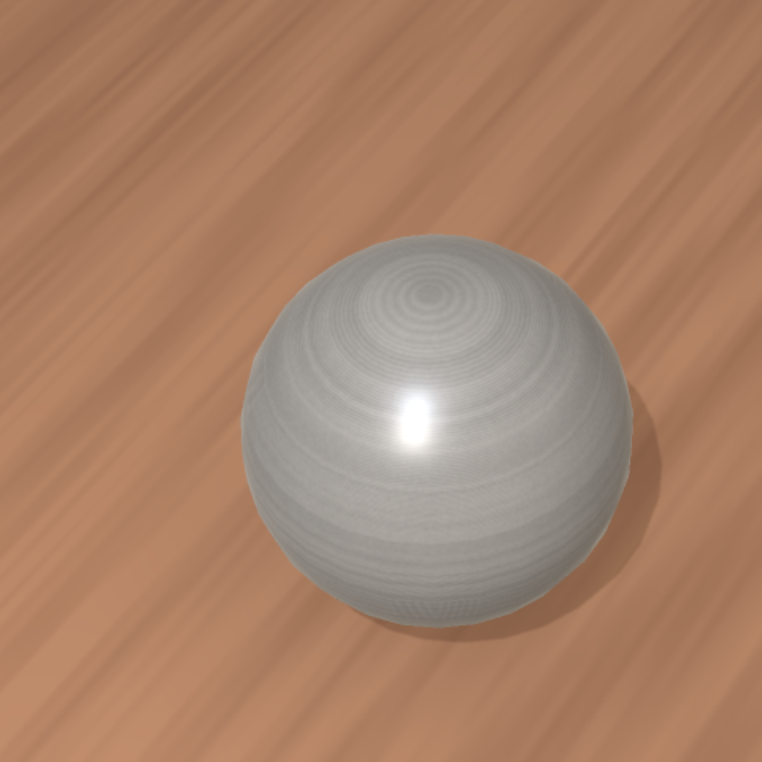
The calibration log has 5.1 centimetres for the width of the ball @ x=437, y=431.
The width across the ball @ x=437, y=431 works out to 5.1 centimetres.
